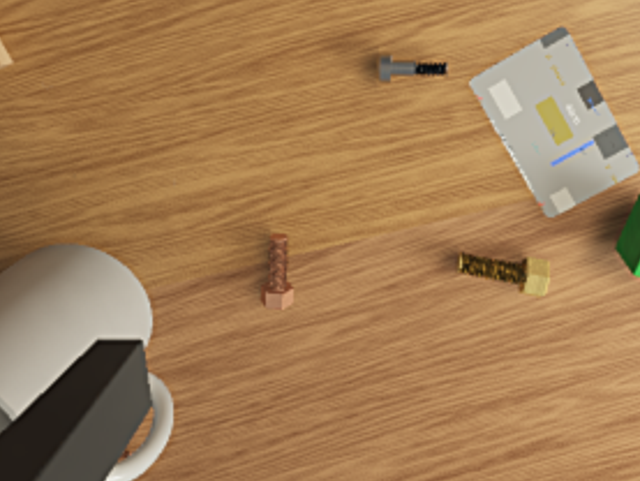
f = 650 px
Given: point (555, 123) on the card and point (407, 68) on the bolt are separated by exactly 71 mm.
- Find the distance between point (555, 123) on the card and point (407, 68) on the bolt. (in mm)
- 71 mm
